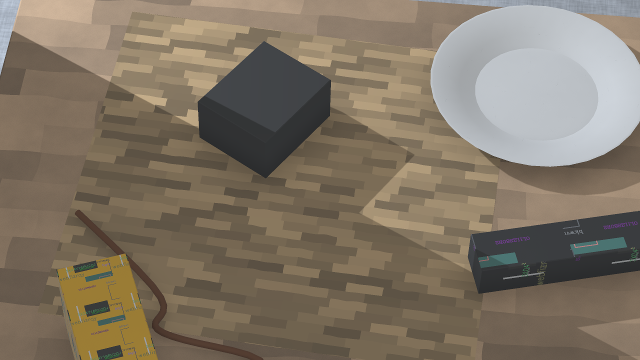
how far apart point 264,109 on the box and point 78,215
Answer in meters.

0.22 metres

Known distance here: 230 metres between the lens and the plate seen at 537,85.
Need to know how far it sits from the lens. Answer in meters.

I think there's been a mix-up: it looks like 1.95 metres, not 230 metres.

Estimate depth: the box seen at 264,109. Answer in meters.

1.85 metres

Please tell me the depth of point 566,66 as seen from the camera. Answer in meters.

1.97 metres

